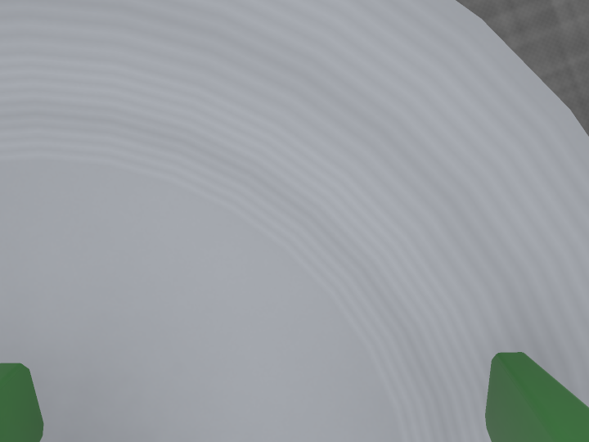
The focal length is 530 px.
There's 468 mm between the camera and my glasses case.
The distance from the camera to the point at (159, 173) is 107 mm.
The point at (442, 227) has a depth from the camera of 101 mm.
